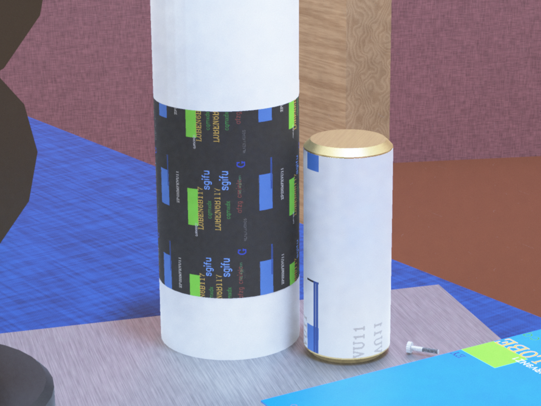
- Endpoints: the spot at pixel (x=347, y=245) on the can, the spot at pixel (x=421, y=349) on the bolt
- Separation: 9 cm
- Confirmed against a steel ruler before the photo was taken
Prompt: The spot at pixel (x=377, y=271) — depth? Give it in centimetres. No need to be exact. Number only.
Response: 91

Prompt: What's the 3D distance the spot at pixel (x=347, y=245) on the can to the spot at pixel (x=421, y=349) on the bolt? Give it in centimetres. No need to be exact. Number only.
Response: 9

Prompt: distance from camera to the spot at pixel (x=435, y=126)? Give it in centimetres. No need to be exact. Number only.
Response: 369

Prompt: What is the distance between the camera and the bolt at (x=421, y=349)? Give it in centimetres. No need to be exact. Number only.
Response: 93

